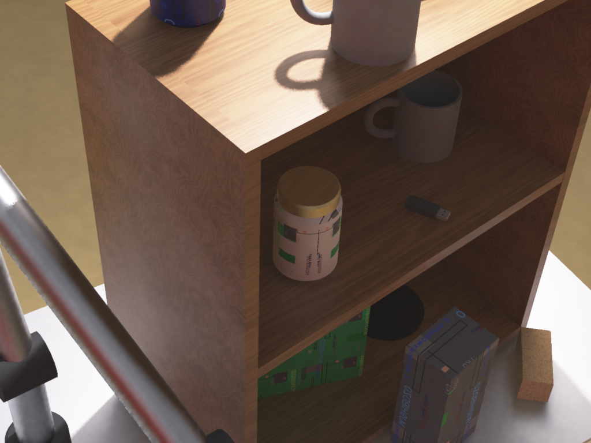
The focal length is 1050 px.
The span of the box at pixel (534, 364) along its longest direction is 9.2 centimeters.
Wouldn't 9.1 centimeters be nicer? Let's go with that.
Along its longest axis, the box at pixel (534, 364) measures 9.2 centimeters.
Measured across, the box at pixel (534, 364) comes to 4.3 centimeters.
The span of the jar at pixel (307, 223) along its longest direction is 11.3 centimeters.
